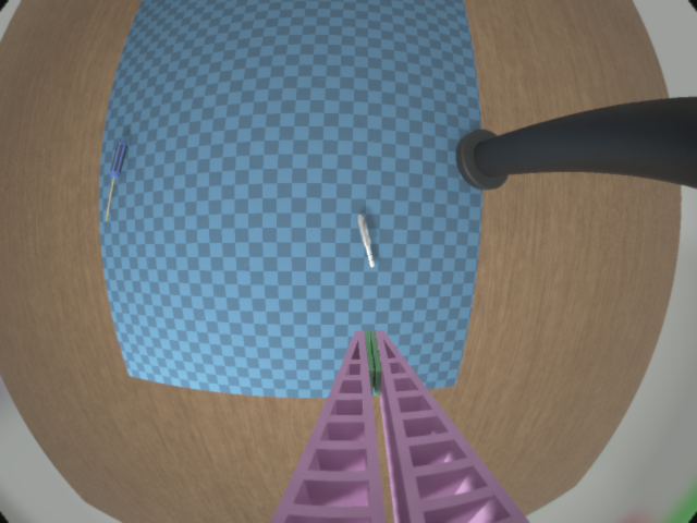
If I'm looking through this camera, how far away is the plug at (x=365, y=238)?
approx. 0.336 m
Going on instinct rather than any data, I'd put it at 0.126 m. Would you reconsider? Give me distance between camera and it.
approx. 0.336 m
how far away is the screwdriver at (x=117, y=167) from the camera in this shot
approx. 0.275 m
